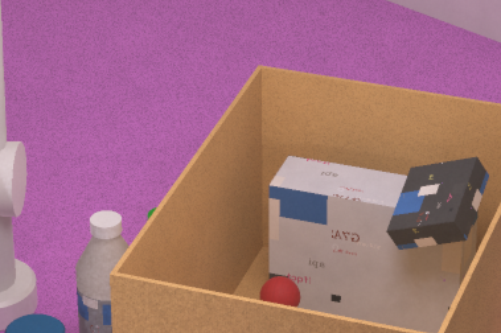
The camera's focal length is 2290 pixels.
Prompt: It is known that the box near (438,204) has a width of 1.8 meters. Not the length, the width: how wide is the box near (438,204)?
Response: About 0.08 meters, going by the photo. Is 1.8 meters a typo?

